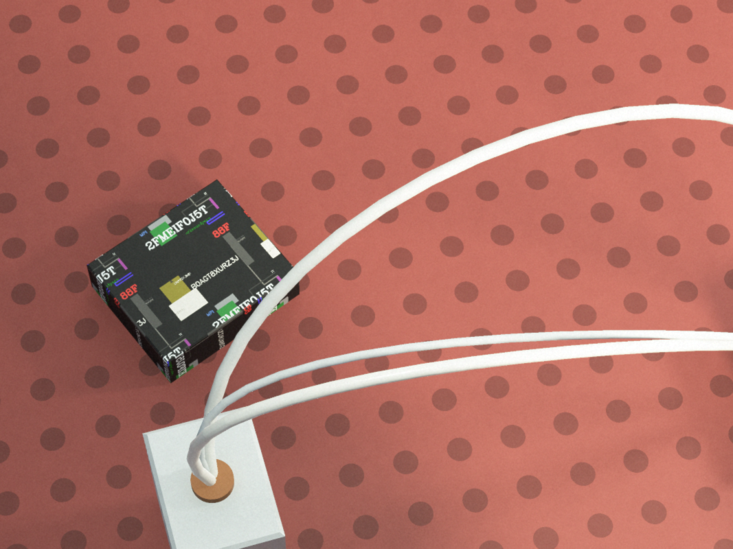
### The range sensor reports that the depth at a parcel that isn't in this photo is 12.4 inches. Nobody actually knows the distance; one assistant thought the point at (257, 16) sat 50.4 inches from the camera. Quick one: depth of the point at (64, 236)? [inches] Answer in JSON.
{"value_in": 41.5}

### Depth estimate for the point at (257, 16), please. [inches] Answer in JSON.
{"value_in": 44.3}

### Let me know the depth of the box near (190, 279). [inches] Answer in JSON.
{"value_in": 39.9}

